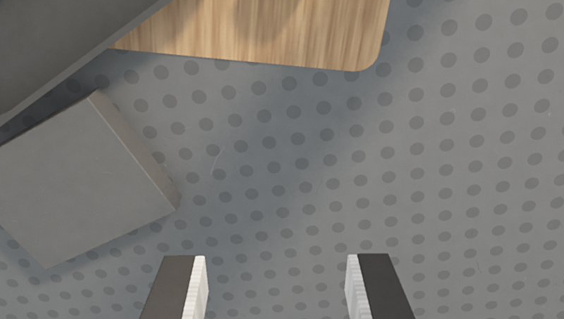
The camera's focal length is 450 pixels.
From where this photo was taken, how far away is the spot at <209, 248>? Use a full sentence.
The z-distance from the camera to the spot at <209, 248> is 410 millimetres.
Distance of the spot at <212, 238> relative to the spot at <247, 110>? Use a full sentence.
The straight-line distance between the spot at <247, 110> and the spot at <212, 238> is 130 millimetres.
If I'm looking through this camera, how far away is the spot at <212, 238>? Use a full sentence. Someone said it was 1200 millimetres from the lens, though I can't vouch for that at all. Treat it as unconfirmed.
The camera depth at the spot at <212, 238> is 404 millimetres.
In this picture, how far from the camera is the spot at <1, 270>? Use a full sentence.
The z-distance from the camera to the spot at <1, 270> is 428 millimetres.
